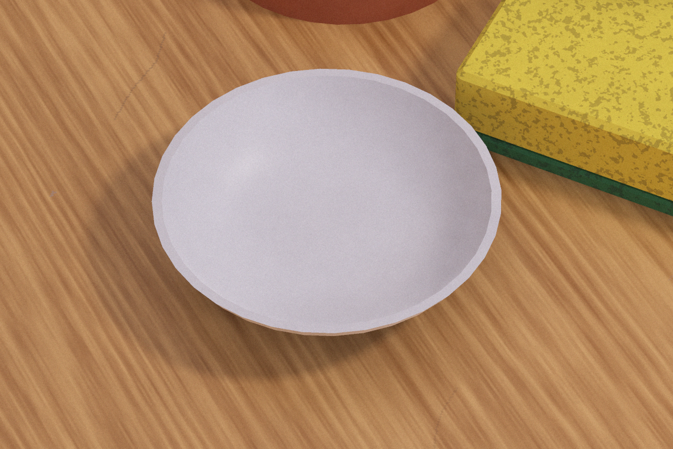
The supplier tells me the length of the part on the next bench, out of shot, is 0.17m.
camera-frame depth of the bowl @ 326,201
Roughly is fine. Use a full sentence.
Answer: The camera is separated from the bowl @ 326,201 by 0.86m.
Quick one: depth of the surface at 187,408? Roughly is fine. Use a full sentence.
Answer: The camera sees the surface at 187,408 at a depth of 0.81m.
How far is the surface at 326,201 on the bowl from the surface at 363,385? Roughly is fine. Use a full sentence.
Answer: From the surface at 326,201 on the bowl to the surface at 363,385 it is 0.07m.
